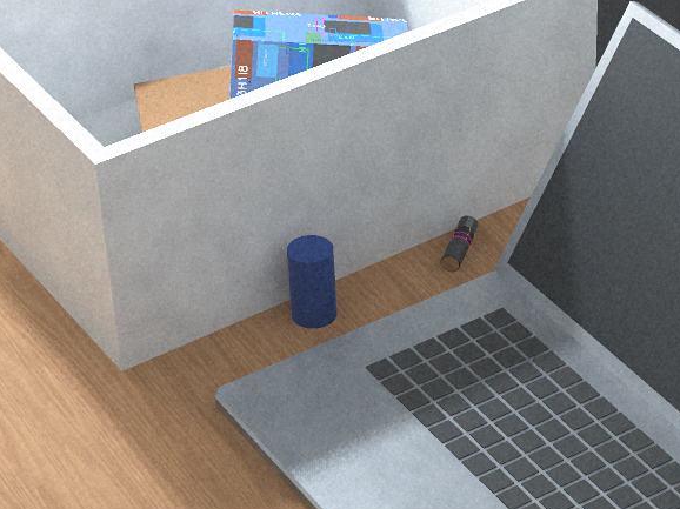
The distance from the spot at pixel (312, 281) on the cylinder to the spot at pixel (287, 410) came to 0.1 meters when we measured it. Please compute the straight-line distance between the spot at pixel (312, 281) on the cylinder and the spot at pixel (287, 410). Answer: 0.1 meters.
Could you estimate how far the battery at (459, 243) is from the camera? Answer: 1.59 meters.
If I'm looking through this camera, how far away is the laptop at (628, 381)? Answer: 1.47 meters.
